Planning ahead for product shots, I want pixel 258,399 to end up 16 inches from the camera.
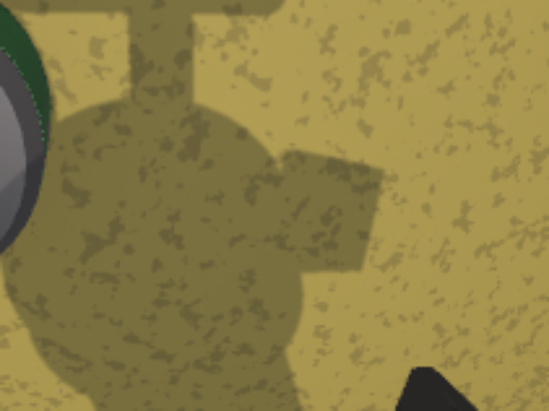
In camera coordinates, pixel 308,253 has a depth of 8.7 inches.
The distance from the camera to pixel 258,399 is 10 inches.
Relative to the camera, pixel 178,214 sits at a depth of 7.9 inches.
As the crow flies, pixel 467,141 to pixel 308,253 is 2.5 inches.
